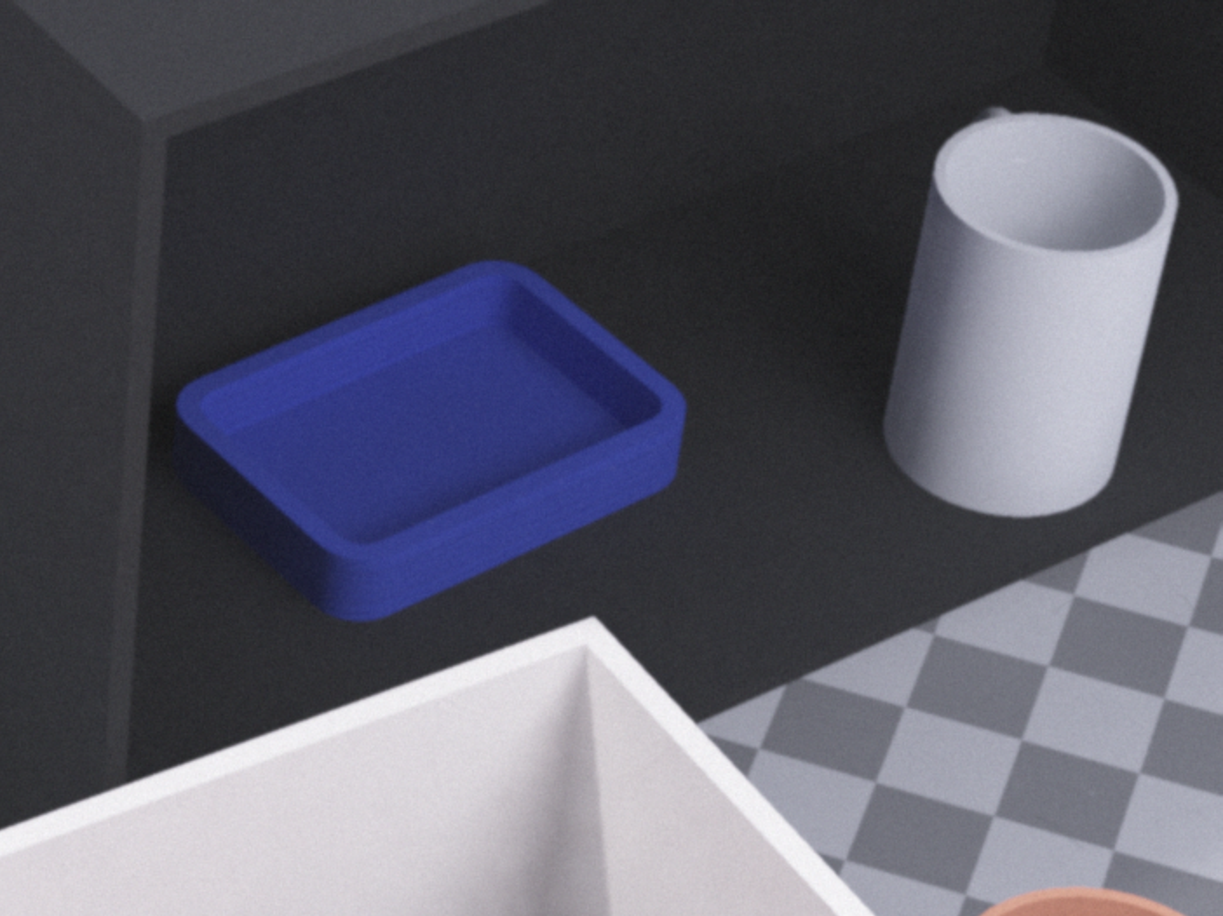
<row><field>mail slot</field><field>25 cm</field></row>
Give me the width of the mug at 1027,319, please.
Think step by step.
Depth ≈ 135.2 cm
Edges: (911, 289), (1144, 341)
Span in pixels = √((1144 - 911)² + (341 - 289)²) = 239 px
Focal length ≈ 4810 px
Physical span = depth · span in pixels / focal length = 135.2 · 239 / 4810 = 6.7 cm
